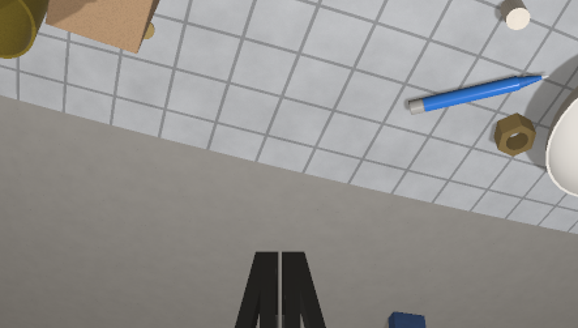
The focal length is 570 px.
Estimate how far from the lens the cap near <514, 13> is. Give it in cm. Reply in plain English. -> Roughly 45.1 cm.
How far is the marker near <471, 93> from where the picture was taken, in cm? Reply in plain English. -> Depth: 52.3 cm.
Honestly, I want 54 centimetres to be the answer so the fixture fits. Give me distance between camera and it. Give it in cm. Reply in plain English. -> It's 52.3 cm away.
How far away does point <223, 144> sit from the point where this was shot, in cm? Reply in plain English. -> Around 59.7 cm.
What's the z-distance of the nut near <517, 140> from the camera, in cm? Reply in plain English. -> Close to 57.2 cm.
